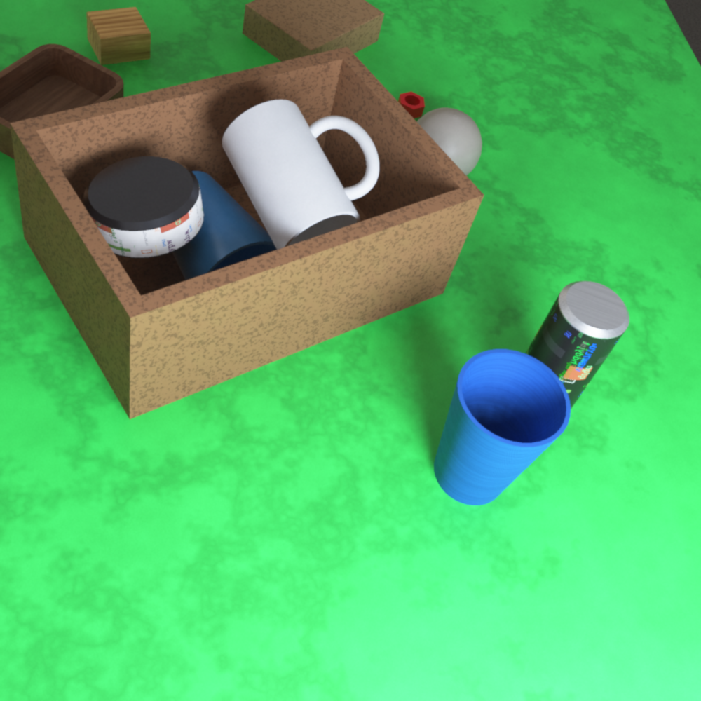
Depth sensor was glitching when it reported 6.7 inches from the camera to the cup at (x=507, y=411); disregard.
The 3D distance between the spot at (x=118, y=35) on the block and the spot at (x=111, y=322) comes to 15.8 inches.
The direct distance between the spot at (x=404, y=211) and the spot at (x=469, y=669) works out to 13 inches.
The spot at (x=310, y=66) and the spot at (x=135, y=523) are 16 inches apart.
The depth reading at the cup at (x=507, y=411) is 26.9 inches.
